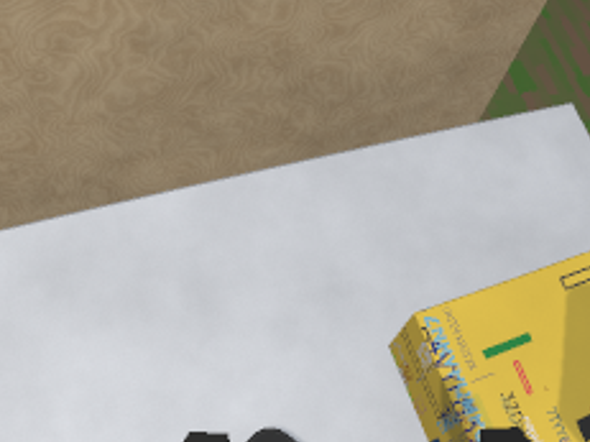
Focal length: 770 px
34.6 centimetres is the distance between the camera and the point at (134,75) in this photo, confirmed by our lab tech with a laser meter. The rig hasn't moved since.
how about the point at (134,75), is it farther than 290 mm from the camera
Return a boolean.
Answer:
True
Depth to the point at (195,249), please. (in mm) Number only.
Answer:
320
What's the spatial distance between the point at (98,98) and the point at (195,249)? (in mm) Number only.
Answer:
92
